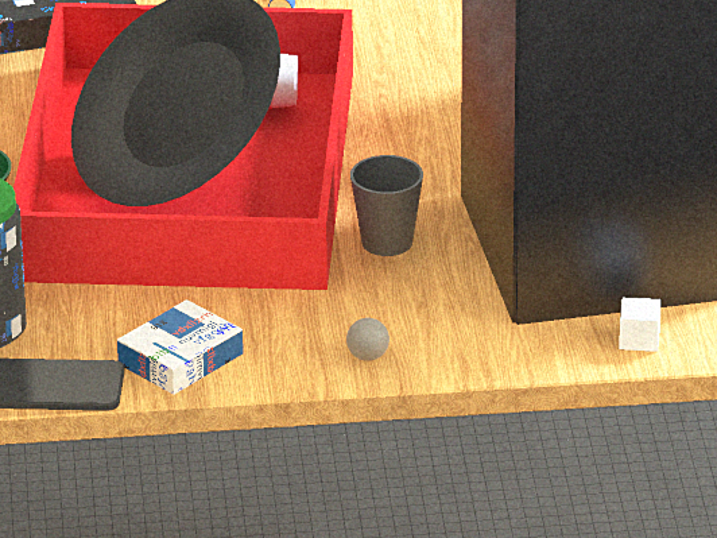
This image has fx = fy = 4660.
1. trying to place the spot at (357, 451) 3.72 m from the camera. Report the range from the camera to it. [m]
5.31 m
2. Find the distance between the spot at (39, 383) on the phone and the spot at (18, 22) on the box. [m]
0.61 m
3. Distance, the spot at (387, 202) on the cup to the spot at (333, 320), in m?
0.13 m
